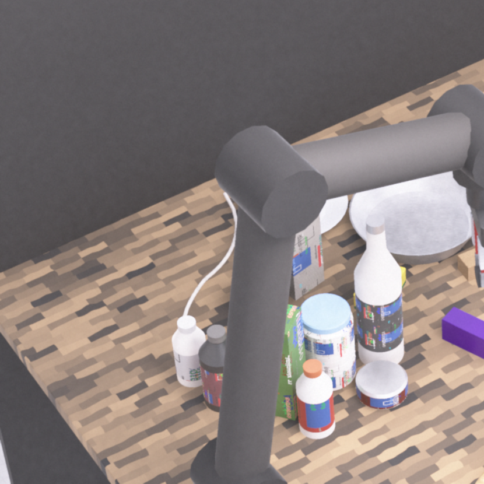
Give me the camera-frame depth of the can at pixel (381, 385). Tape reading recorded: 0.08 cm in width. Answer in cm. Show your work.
0.08 cm can't be right, so I'll go by the picture.
Real size ≈ 8.3 cm
Opposite edges: (356, 384), (407, 384)
Size in the image = 407 − 356 = 51 px
Focal length ≈ 2030 px
Depth = focal length × real size / size in the image = 2030 × 8.3 / 51 = 330.4 cm
